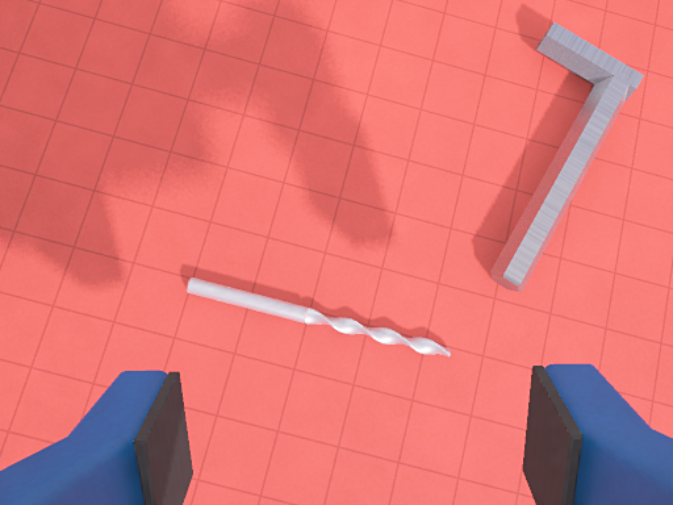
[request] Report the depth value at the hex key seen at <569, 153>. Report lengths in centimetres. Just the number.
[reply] 15.8
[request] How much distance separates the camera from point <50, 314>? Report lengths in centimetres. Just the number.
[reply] 14.7
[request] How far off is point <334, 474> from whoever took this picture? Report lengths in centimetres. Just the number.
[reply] 14.5
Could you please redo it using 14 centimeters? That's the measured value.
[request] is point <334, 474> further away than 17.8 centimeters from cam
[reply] No
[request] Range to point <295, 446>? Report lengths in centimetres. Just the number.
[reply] 14
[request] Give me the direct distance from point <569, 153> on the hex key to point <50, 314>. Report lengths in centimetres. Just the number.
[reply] 13
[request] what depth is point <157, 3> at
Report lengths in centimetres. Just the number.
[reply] 15.8
